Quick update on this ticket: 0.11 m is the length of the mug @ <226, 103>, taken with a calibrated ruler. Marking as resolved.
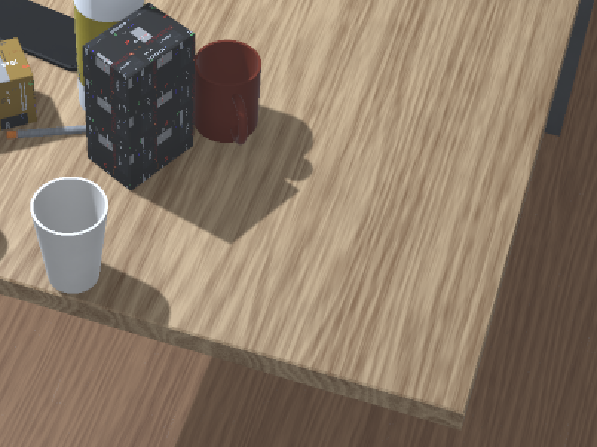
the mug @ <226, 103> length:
0.11 m.
